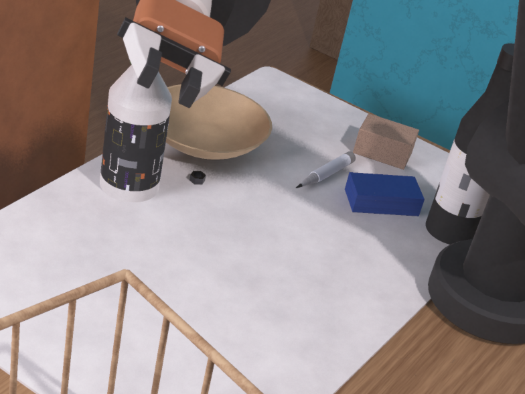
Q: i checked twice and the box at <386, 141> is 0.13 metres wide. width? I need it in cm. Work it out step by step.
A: Real size ≈ 13.0 cm (from the question)
No estimate is needed, so the answer is 13.0 cm.
